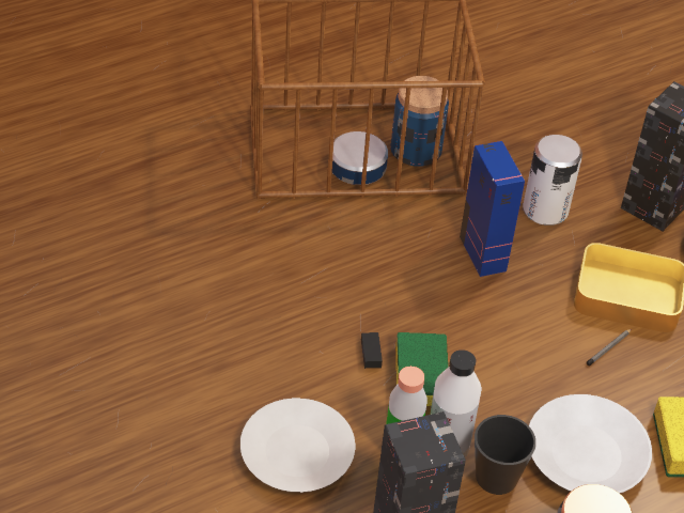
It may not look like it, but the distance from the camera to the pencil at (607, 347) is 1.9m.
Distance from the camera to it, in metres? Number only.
1.9
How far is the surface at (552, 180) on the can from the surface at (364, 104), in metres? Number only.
0.34
